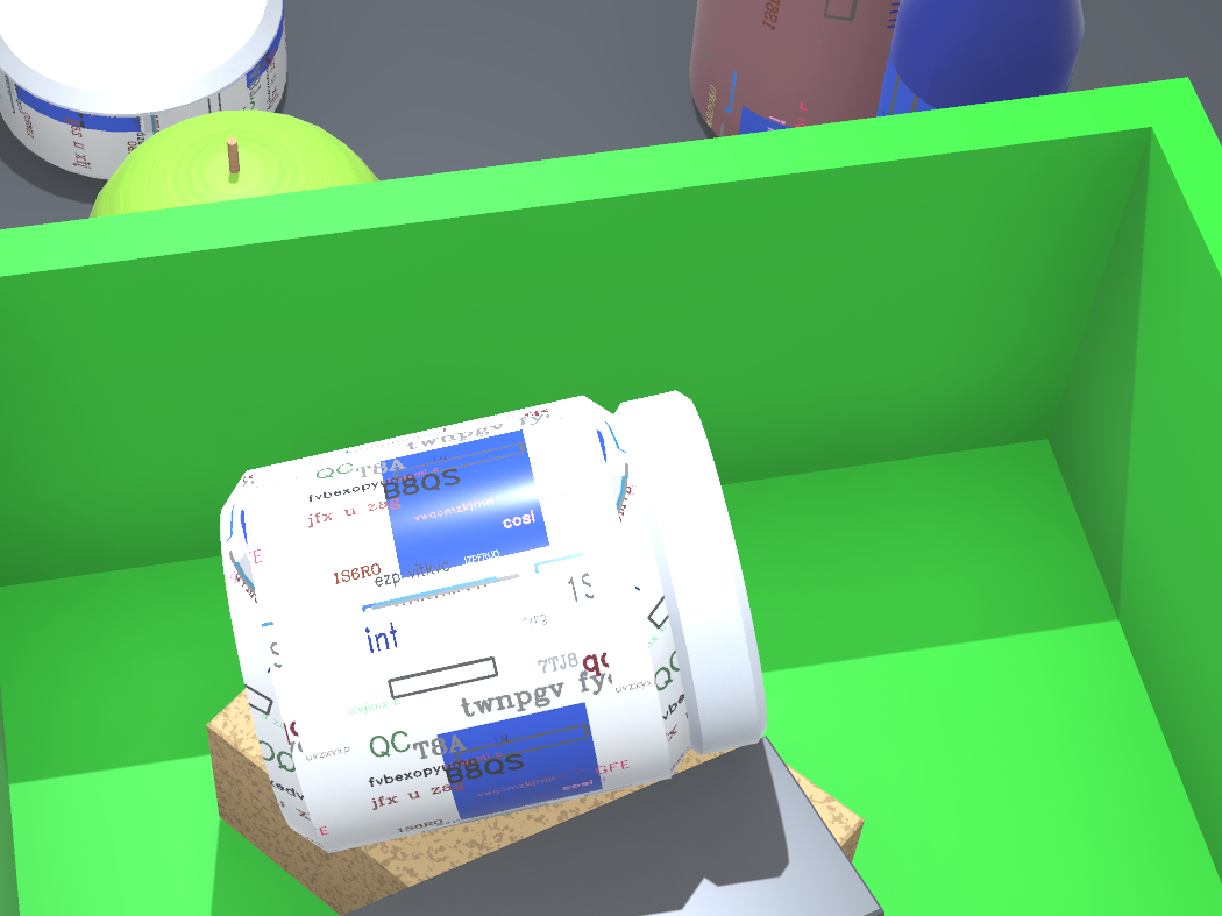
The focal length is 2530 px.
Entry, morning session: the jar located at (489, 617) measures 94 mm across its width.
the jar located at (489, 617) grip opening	94 mm
